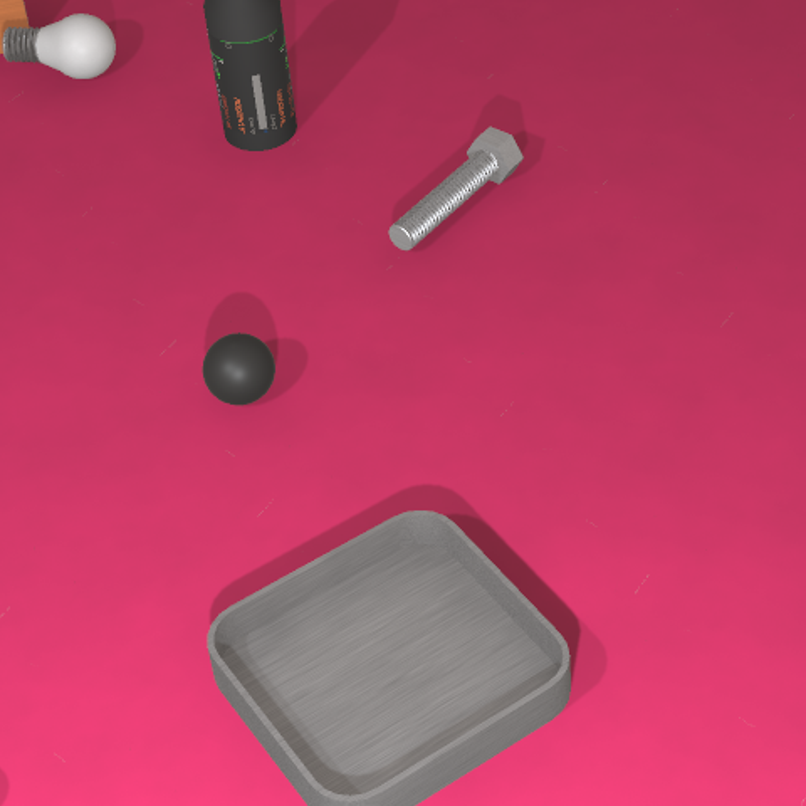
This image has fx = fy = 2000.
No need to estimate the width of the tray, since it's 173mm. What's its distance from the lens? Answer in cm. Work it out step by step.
True size = 17.3 cm, as given
Edge pixels: (262, 744), (513, 586)
Size in the image = sqrt((513 - 262)^2 + (744 - 586)^2) = 297 px
Distance = focal length * true size / size in the image = 2000 * 17.3 / 297 = 116.5 cm
